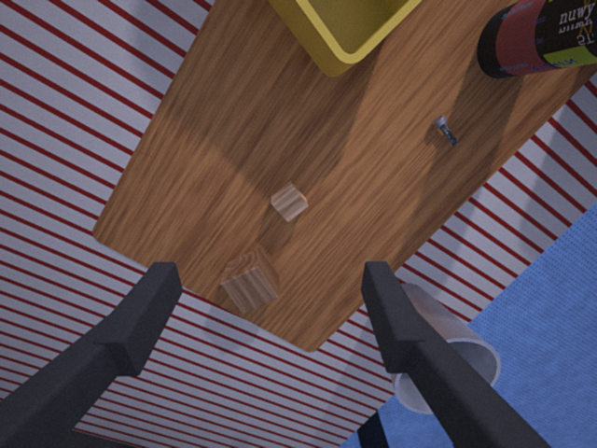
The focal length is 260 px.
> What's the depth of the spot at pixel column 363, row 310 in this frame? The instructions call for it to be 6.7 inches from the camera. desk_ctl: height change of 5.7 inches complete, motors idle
10.7 inches
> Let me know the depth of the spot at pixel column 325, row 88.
7.6 inches
